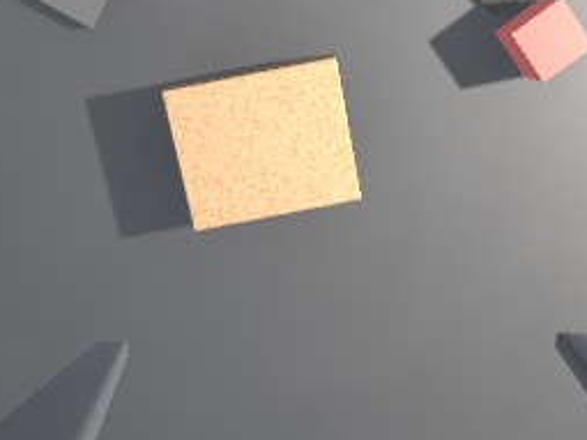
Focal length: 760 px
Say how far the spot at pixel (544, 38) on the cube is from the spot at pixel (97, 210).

about 23 centimetres

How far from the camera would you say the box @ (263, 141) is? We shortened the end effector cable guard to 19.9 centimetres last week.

about 35.2 centimetres

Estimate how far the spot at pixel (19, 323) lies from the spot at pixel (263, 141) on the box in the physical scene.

about 16.5 centimetres

